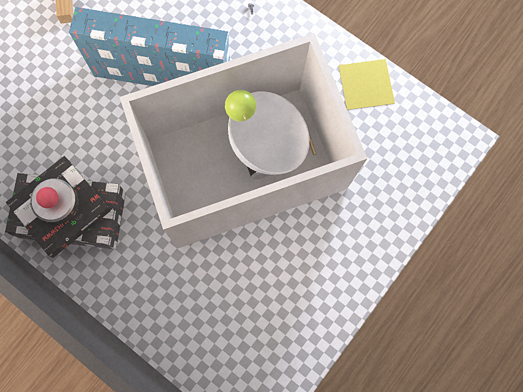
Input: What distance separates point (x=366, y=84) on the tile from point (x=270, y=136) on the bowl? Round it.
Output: around 26 cm
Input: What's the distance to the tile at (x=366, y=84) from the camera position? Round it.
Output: around 132 cm
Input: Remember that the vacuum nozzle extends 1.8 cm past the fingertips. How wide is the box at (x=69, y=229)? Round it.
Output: around 15 cm
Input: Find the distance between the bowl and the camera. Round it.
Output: around 125 cm
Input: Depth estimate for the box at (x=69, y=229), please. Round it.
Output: around 115 cm
